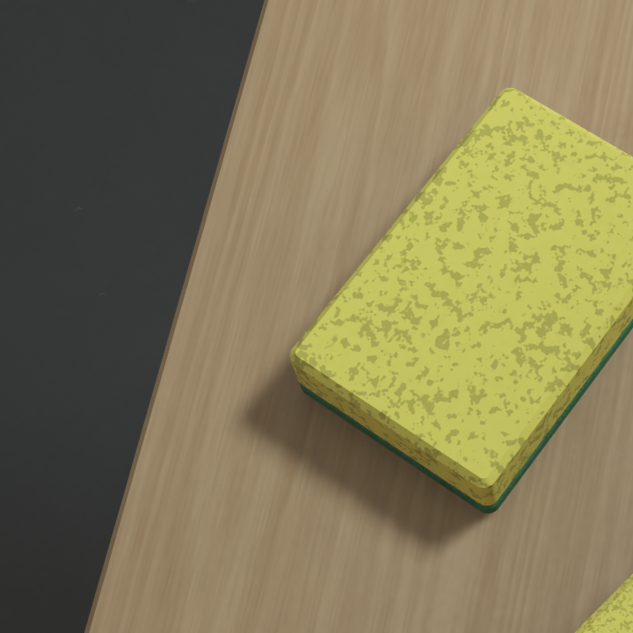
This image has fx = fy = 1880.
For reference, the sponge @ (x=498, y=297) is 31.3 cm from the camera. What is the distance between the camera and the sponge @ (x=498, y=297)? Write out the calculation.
Distance ≈ 31.3 cm (from the question)
So the depth is 31.3 cm.
